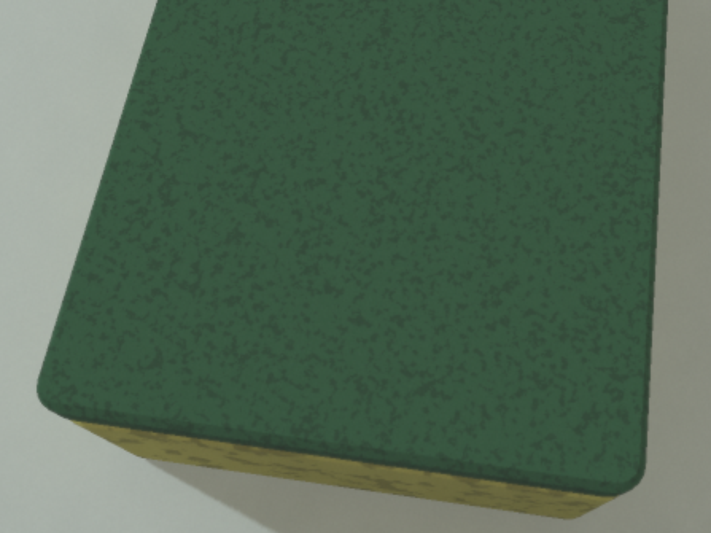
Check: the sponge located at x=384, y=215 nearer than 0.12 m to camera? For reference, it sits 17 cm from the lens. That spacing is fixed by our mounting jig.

no

